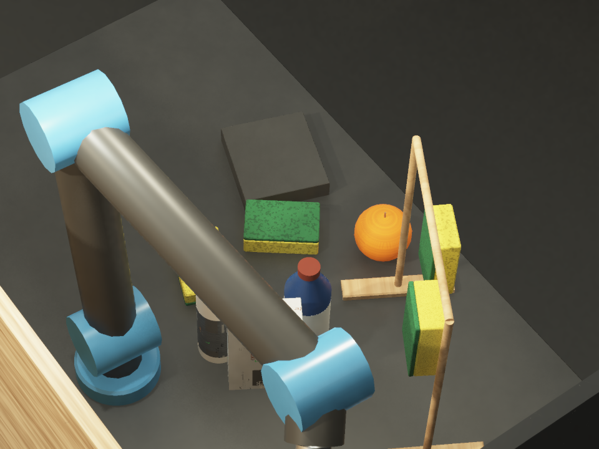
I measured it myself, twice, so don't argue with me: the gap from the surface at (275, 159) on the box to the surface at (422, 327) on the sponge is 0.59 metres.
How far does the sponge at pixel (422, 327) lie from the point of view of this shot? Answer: Approx. 2 metres
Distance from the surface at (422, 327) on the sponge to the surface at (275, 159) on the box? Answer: 0.59 metres
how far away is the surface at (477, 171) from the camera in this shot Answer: Approx. 3.53 metres
